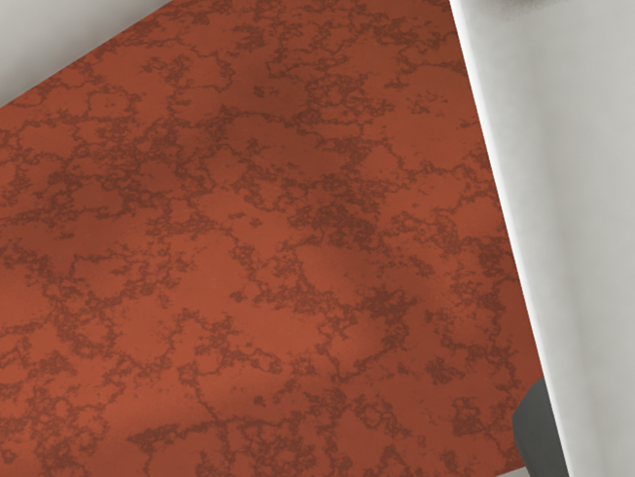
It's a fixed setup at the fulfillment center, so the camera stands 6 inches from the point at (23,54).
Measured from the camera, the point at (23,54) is 6 inches away.
